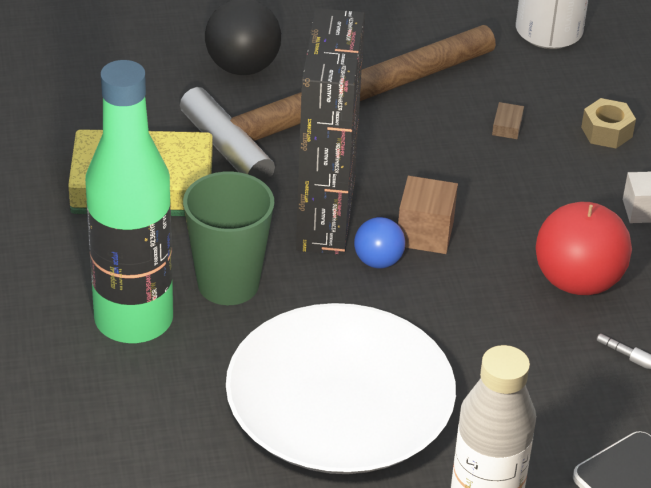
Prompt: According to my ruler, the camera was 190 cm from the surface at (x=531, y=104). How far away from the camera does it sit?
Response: 190 cm

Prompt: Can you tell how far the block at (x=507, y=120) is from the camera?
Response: around 186 cm

